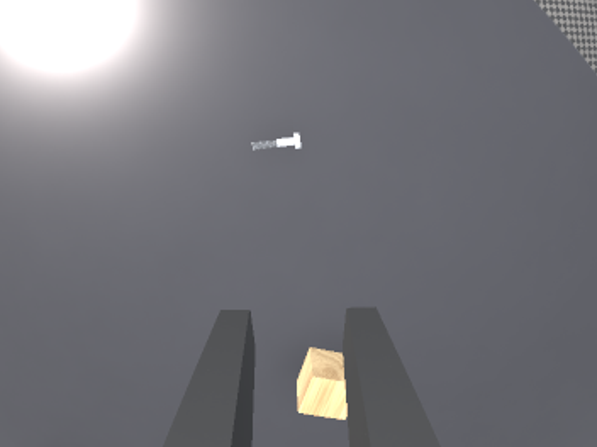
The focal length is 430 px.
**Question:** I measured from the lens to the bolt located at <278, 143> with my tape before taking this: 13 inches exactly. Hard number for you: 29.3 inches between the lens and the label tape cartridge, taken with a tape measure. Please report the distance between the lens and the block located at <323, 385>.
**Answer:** 14.4 inches

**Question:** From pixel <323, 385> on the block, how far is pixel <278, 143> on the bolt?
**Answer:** 8.5 inches

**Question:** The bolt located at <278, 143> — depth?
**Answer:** 13 inches

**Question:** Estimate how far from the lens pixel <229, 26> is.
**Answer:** 12.1 inches

